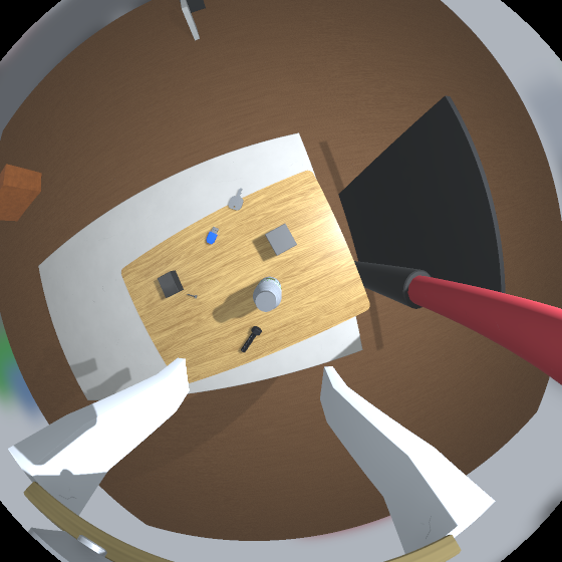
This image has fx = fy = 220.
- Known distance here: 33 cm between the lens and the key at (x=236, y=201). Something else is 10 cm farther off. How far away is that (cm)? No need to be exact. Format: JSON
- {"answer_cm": 43}
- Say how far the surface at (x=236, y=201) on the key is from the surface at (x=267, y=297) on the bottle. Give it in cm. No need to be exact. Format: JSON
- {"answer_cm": 17}
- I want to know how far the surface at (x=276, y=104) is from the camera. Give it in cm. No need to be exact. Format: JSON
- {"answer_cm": 95}
